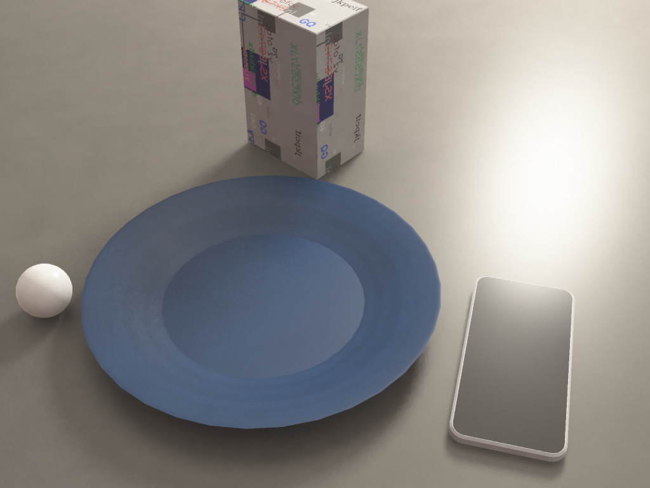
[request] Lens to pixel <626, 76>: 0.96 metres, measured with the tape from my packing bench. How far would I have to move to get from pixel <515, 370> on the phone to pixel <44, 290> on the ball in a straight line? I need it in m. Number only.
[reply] 0.361
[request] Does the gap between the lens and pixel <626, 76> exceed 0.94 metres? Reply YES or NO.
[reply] YES
